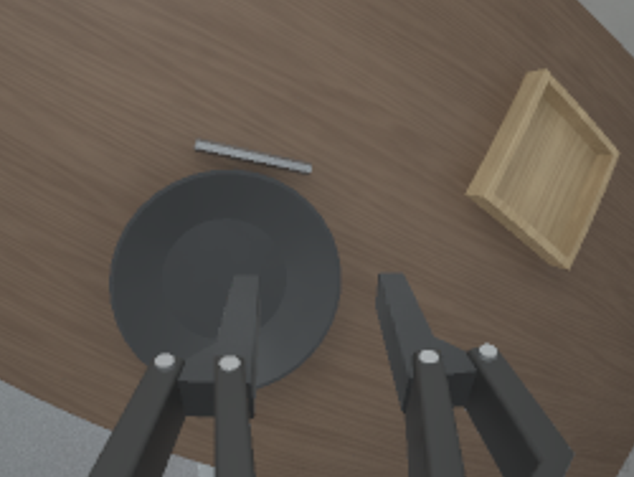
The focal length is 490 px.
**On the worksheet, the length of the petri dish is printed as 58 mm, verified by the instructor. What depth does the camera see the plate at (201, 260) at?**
approx. 334 mm

